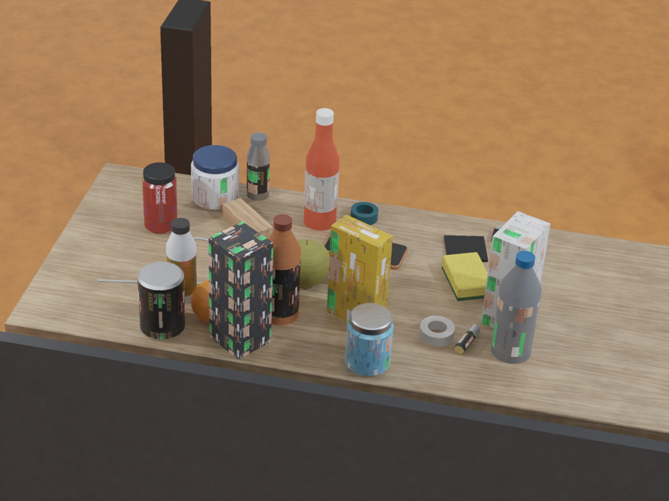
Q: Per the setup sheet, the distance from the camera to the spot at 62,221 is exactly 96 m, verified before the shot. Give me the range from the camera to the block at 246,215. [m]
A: About 2.47 m.
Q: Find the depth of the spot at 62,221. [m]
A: That 96 m doesn't fit this picture. I'd estimate 3.92 m.
